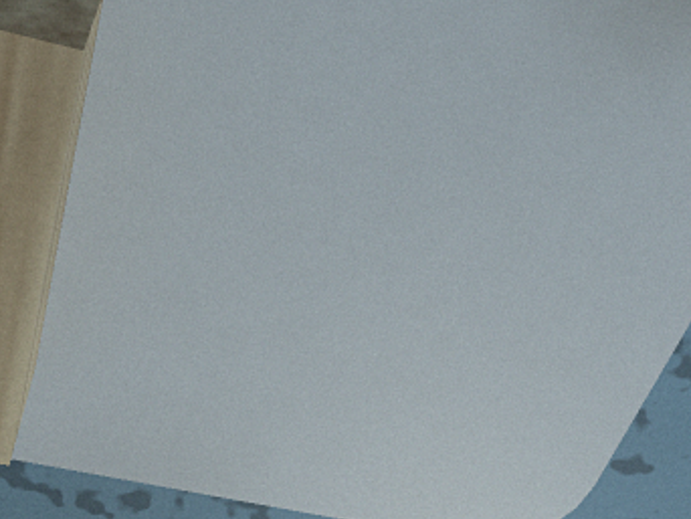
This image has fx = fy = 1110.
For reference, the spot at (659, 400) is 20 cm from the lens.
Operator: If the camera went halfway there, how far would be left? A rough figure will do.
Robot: 10 cm
